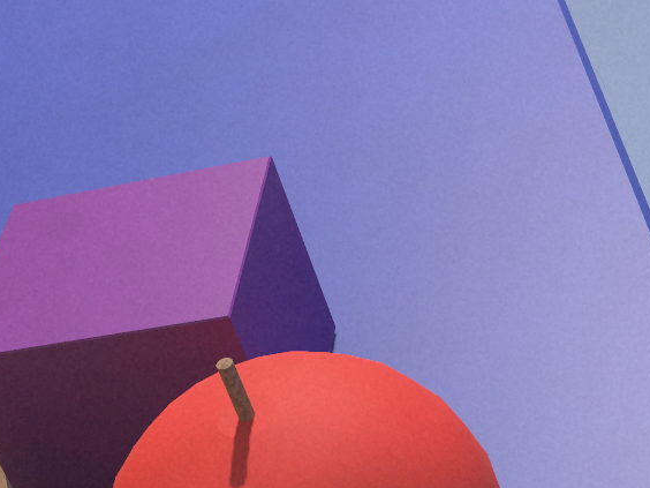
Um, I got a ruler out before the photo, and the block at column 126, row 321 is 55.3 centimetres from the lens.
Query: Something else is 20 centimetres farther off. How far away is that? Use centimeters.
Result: It works out to 75.3 centimetres.
